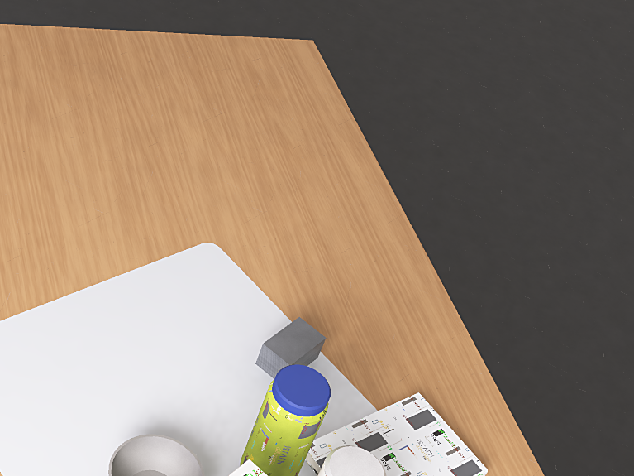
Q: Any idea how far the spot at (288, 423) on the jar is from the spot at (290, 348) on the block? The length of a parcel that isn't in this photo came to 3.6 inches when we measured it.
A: 8.4 inches
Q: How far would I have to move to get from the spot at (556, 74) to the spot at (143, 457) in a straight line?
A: 123.5 inches
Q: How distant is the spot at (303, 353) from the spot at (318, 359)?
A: 2.3 inches
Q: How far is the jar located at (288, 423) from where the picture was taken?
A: 45.1 inches
